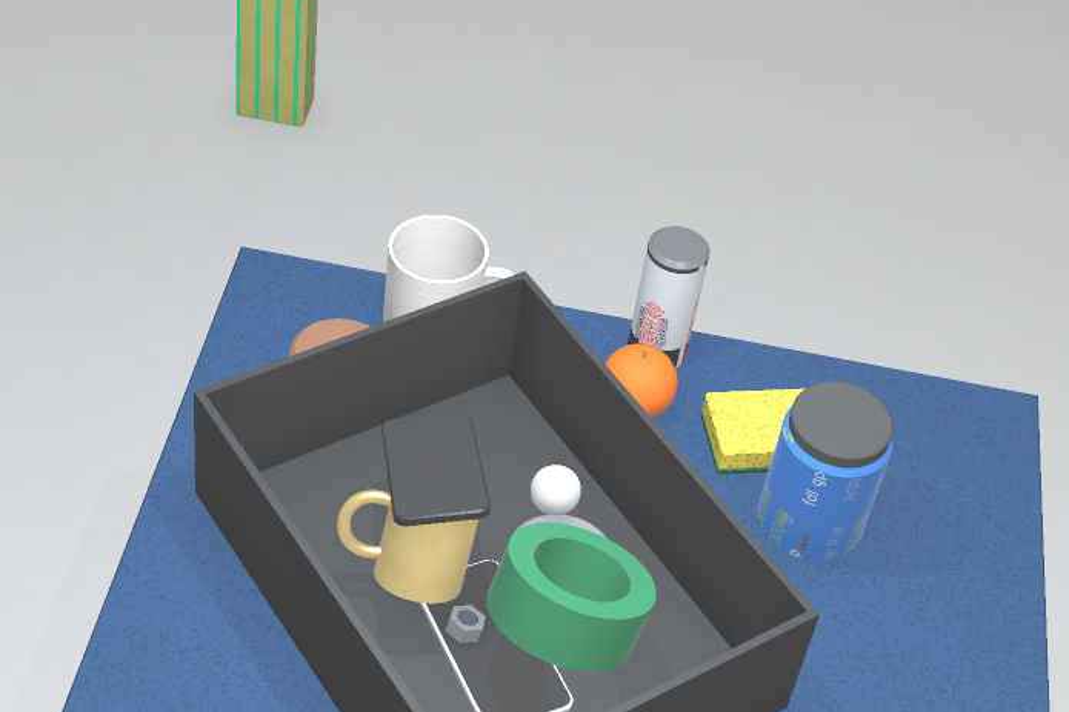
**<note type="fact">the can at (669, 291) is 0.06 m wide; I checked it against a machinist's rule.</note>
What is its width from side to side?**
That's given as 0.06 m.

